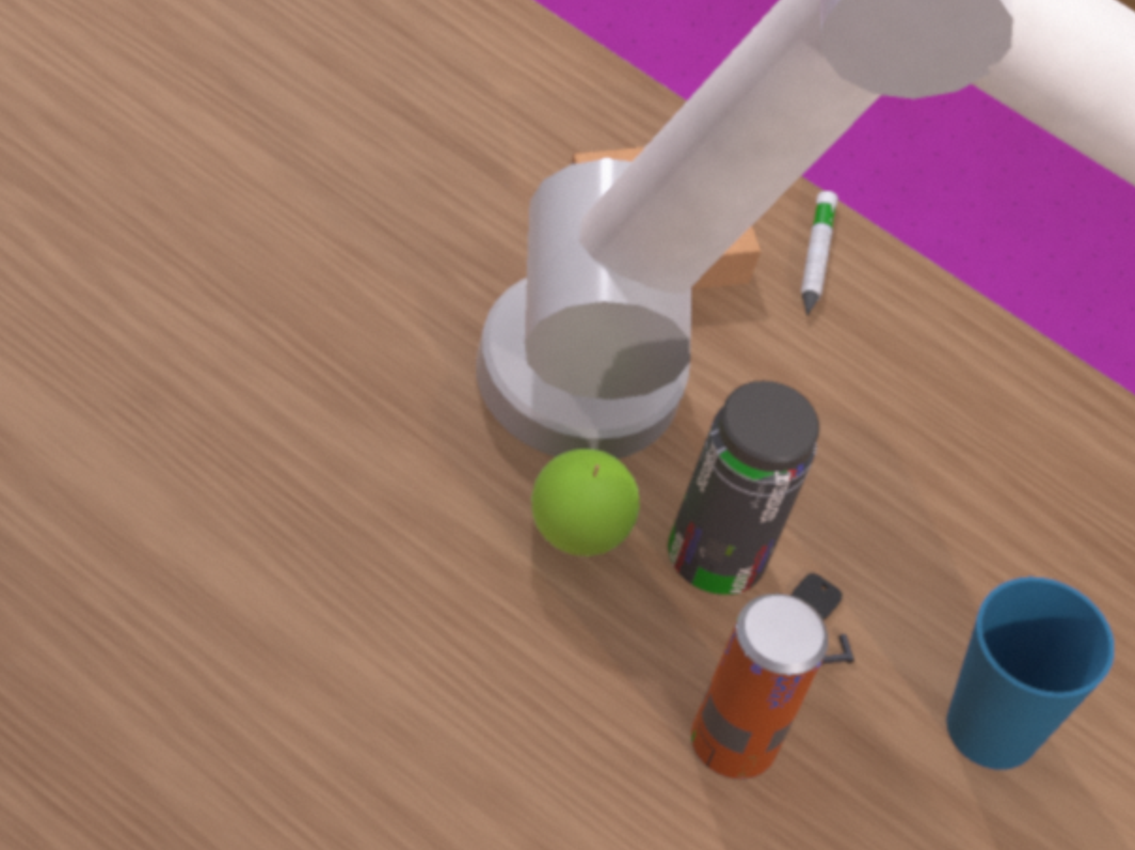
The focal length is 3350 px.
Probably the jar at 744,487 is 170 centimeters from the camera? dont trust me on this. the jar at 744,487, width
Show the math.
Depth ~ 199.1 cm
Endpoints: (695, 468), (791, 507)
Apparent span = sqrt((791 - 695)**2 + (507 - 468)**2) = 104 px
Real span = depth * apparent span / focal length = 199.1 * 104 / 3350 = 6.2 cm
